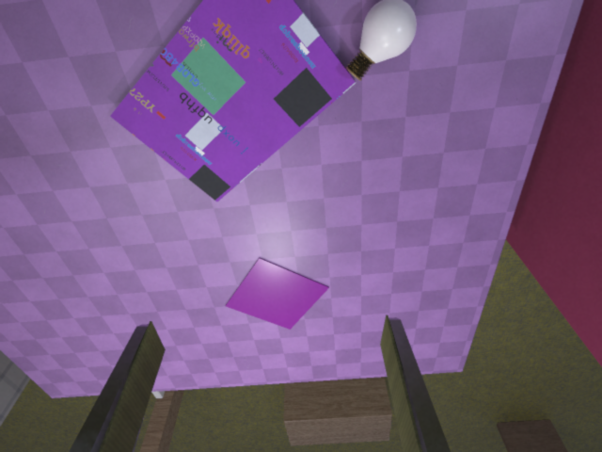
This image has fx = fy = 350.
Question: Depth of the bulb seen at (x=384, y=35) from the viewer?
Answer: 0.246 m

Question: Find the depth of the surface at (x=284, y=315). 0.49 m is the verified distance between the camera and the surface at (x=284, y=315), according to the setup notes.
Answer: 0.49 m

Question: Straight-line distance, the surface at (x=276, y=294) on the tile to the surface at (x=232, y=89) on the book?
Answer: 0.266 m

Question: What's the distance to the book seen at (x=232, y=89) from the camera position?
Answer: 0.295 m

